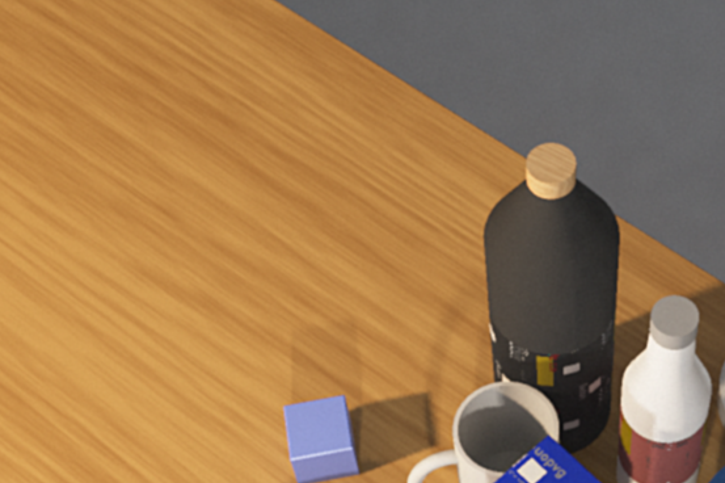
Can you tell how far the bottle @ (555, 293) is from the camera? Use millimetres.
1000 millimeters
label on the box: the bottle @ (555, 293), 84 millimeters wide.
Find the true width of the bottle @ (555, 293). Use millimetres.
84 millimeters
